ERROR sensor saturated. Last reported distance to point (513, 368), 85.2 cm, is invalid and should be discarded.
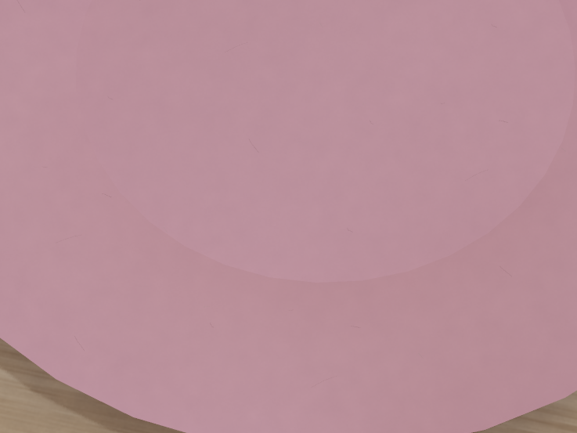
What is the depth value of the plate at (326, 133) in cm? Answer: Around 35 cm
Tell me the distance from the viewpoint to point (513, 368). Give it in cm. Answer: Around 31.4 cm
